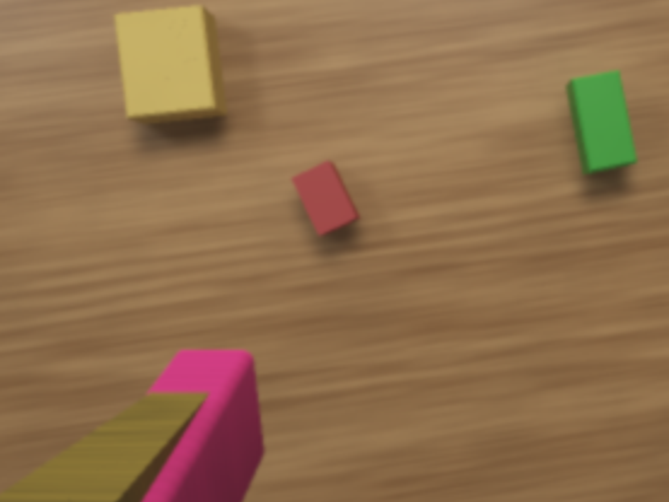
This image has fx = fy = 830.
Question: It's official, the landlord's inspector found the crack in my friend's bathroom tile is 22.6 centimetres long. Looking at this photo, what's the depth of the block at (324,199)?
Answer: 41.8 centimetres

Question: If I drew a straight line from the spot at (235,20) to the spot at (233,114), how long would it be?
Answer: 4.8 centimetres

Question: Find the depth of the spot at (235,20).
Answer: 44.1 centimetres

